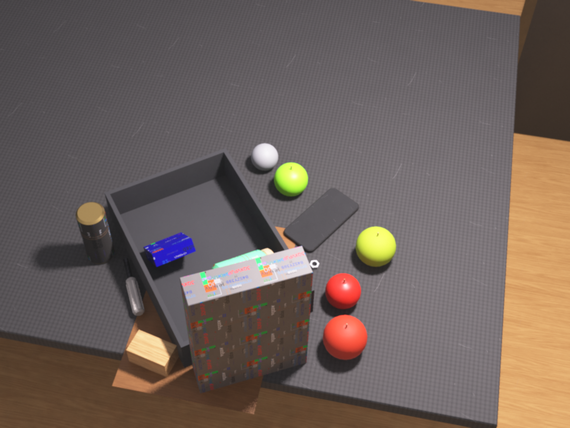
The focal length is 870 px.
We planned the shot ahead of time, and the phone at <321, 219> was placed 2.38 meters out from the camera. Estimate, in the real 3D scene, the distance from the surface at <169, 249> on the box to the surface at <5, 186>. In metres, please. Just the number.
0.57
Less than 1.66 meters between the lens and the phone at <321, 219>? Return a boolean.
False
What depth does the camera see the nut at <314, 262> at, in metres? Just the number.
2.3
